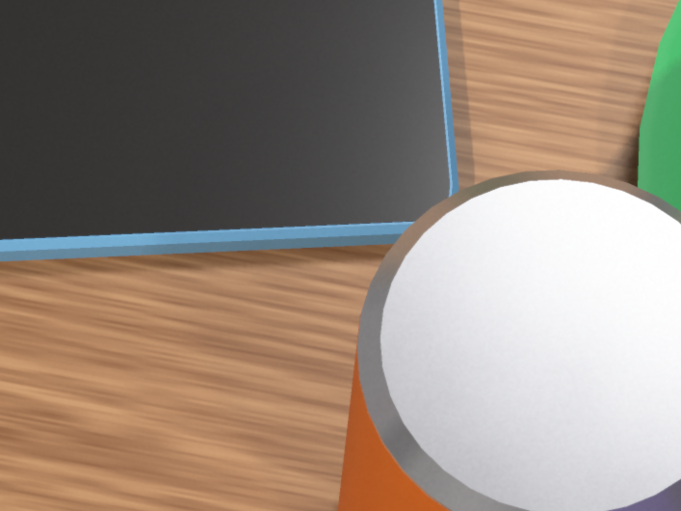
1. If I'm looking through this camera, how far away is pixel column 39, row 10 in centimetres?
Around 87.6cm
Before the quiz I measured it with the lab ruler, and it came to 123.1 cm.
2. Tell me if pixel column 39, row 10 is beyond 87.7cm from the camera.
Yep
